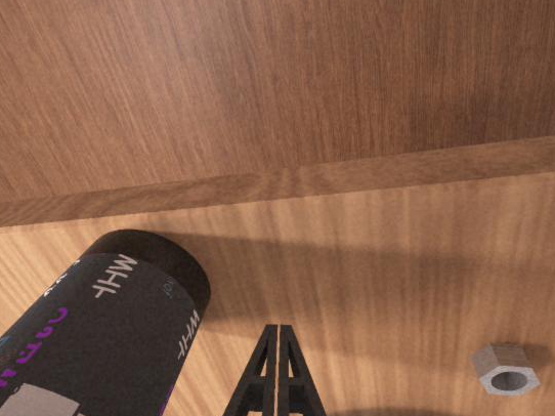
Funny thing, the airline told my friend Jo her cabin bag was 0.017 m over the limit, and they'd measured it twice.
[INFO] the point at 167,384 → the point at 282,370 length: 0.043 m
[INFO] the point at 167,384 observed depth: 0.11 m
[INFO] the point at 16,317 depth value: 0.182 m
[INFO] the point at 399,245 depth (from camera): 0.12 m
